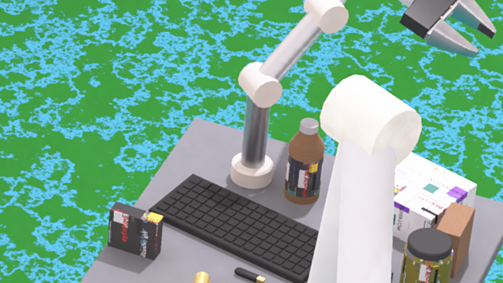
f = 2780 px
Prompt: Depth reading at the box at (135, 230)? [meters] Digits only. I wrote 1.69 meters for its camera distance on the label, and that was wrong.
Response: 4.5

